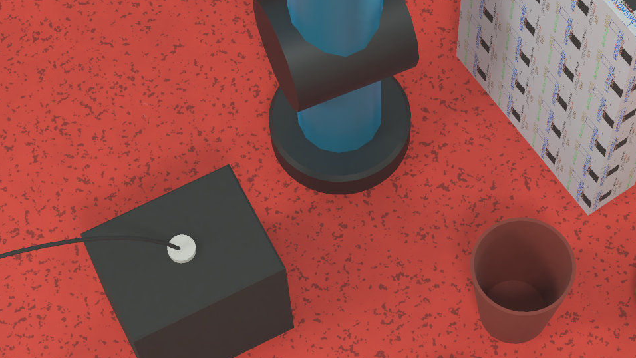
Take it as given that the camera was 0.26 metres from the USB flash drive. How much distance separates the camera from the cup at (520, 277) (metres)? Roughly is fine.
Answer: 1.4
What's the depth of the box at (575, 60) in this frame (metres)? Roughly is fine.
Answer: 1.3
